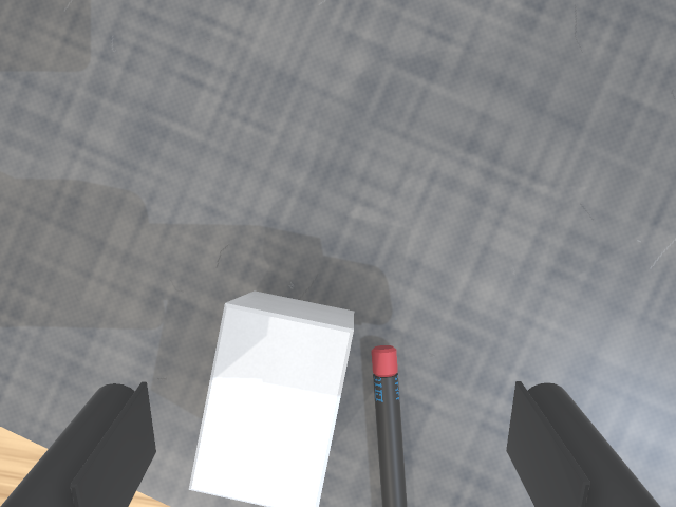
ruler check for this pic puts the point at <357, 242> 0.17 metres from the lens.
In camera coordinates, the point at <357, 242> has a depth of 0.17 metres.
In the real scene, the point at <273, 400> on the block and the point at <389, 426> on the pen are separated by 0.051 metres, point to point.
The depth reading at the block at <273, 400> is 0.13 metres.
